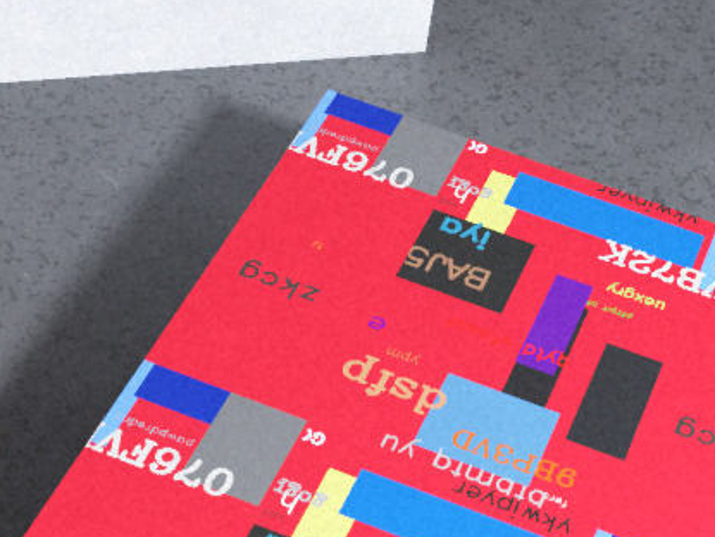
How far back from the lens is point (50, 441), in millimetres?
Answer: 363 mm
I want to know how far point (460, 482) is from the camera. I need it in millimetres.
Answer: 329 mm
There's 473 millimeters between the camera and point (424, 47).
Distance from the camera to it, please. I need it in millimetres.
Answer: 473 mm
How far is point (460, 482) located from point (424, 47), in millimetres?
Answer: 165 mm
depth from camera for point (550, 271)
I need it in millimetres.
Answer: 379 mm
